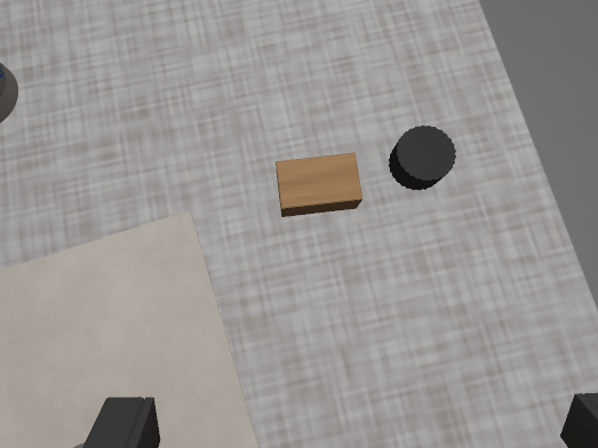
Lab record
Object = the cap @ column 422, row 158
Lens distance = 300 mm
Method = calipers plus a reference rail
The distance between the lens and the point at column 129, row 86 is 332 mm.
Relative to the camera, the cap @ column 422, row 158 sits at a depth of 300 mm.
